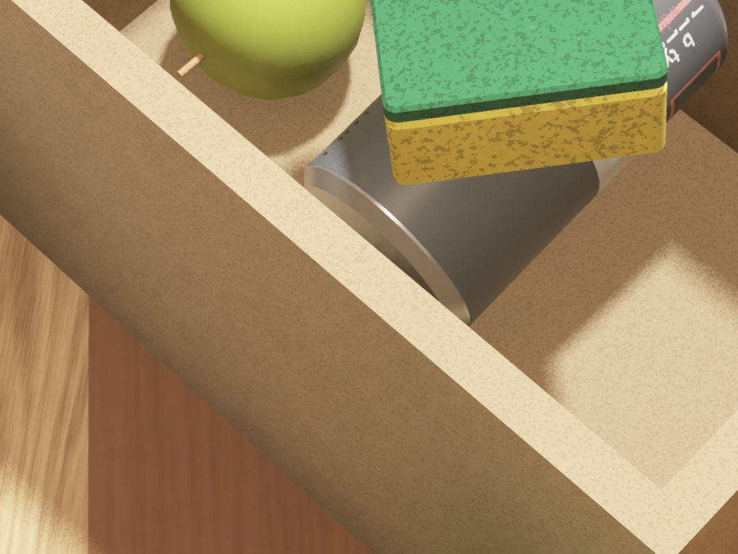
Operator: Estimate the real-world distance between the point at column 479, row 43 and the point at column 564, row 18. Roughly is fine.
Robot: 2 cm
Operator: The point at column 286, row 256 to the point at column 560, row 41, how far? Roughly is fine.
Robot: 9 cm
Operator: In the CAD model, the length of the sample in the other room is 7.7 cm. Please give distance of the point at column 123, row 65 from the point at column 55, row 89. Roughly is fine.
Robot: 4 cm
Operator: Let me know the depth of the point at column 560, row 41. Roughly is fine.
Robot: 52 cm
